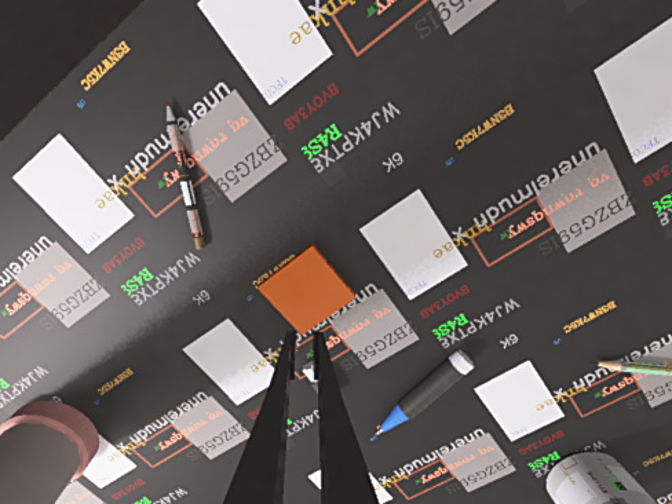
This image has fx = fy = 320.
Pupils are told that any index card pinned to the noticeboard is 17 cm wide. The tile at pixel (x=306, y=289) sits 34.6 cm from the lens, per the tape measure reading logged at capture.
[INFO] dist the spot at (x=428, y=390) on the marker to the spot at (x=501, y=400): 10.8 cm.
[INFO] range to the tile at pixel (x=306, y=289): 34.6 cm.
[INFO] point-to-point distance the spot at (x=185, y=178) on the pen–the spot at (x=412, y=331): 29.9 cm.
